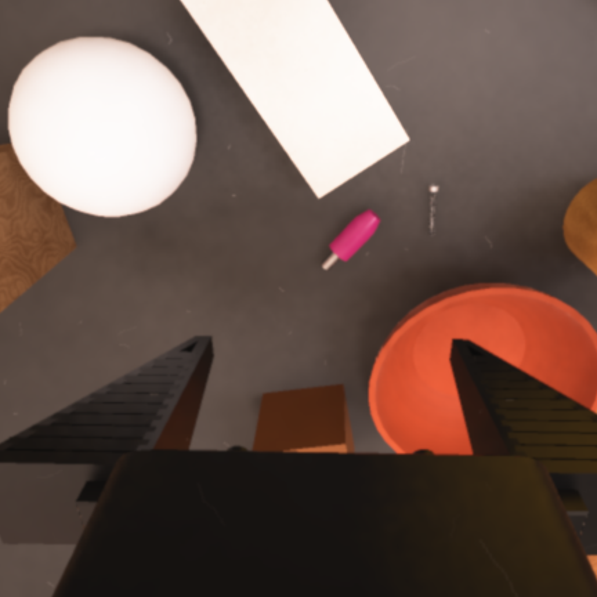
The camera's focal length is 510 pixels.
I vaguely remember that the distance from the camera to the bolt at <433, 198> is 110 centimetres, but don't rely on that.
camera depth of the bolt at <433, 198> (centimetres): 23.5
